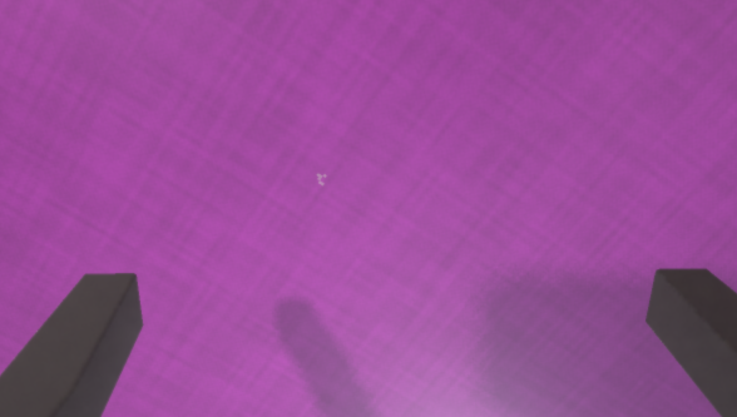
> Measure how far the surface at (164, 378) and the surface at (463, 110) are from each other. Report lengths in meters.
Approx. 0.106 m.
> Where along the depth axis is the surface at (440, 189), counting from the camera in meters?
Approx. 0.158 m.
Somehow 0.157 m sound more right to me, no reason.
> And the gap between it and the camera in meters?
Approx. 0.158 m.
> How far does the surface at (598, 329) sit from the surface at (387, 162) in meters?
Approx. 0.072 m.
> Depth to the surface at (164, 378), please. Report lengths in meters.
Approx. 0.177 m.
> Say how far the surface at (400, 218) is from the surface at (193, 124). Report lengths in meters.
Approx. 0.054 m.
